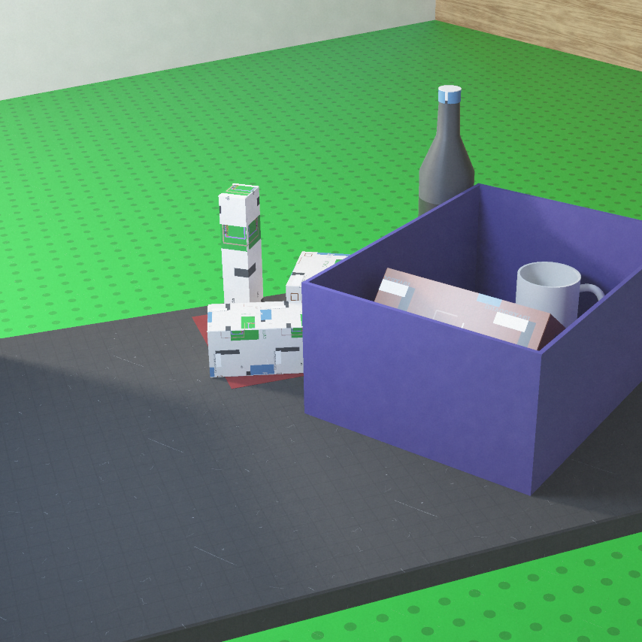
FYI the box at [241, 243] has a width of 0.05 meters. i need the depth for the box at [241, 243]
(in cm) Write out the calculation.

Actual span ≈ 5.0 cm (as stated)
Opposite edges: (221, 244), (260, 242)
Span in the image = √((260 − 221)² + (244 − 242)²) = 39 px
Focal length ≈ 1180 px
Depth = focal length × actual span / span in the image = 1180 × 5.0 / 39 = 151.3 cm
